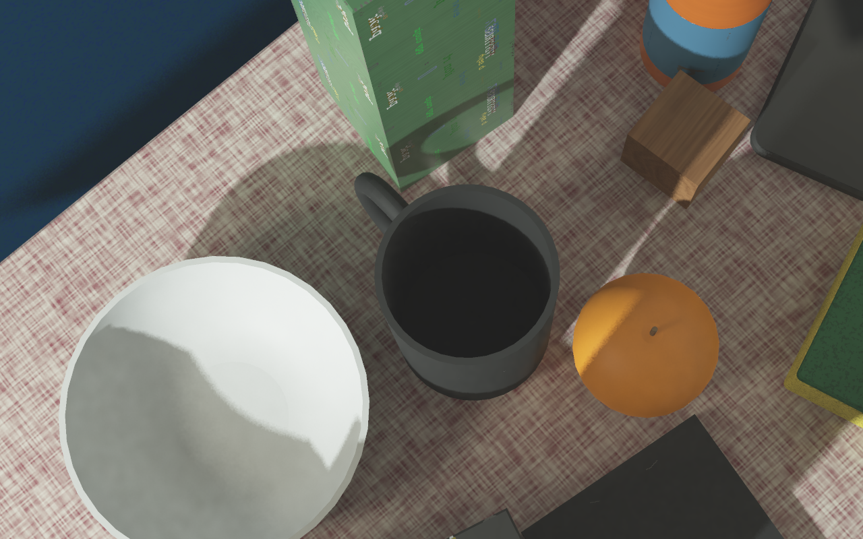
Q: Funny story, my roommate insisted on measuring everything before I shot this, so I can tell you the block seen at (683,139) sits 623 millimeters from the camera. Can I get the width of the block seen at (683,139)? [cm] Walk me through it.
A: Distance ≈ 62.3 cm (as stated)
Edge pixels: (646, 111), (720, 166)
Size in pixels = sqrt((720 - 646)^2 + (166 - 111)^2) = 92 px
Focal length ≈ 1330 px
True size = distance * size in pixels / focal length = 62.3 * 92 / 1330 = 4.3 cm
